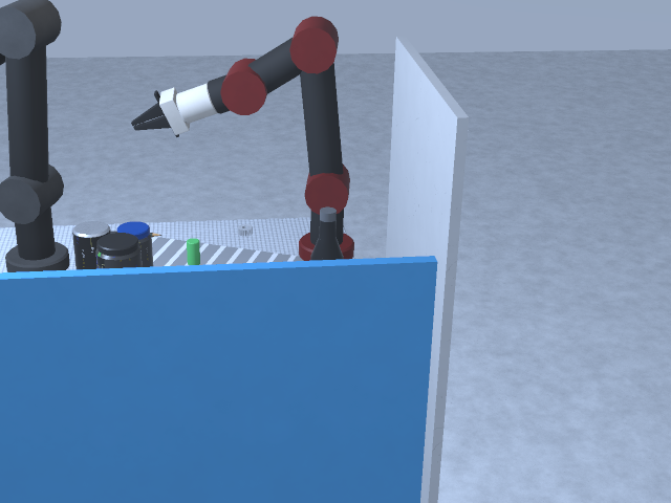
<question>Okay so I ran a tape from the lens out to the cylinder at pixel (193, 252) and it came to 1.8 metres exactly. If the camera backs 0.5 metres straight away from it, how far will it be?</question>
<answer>Going by the figure you gave, it's 2.3 metres.</answer>
